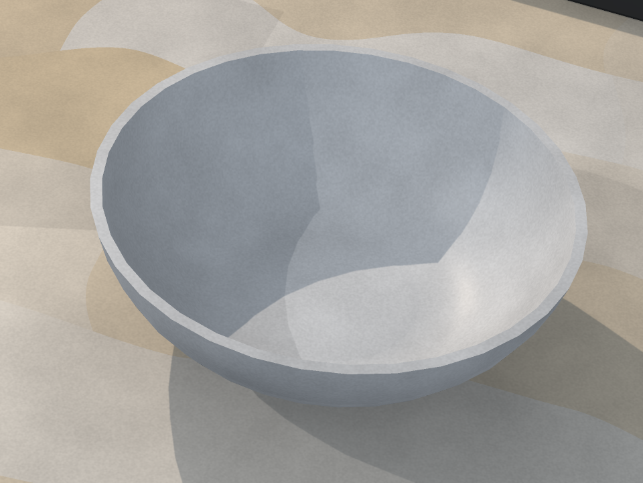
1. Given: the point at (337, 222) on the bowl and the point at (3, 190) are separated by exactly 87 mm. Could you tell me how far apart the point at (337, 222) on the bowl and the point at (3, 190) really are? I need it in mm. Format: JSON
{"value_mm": 87}
